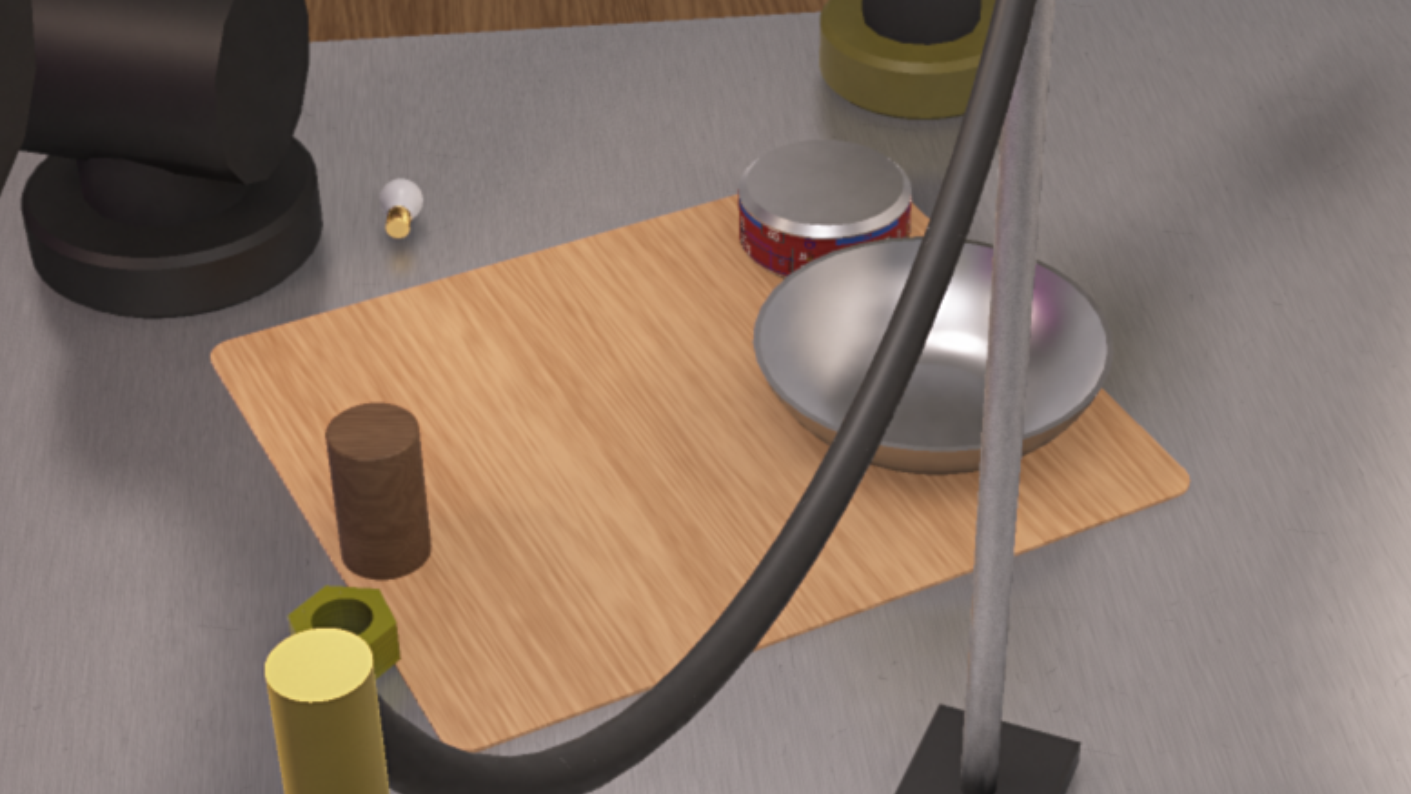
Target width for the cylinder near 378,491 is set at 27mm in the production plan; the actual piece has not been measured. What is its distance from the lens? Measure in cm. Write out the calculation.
Real span ~ 3.7 cm
Opposite edges: (334, 496), (424, 485)
Span in pixels = sqrt((424 - 334)**2 + (496 - 485)**2) = 91 px
Focal length ~ 2660 px
Distance = focal length * real span / span in pixels = 2660 * 3.7 / 91 = 108.2 cm
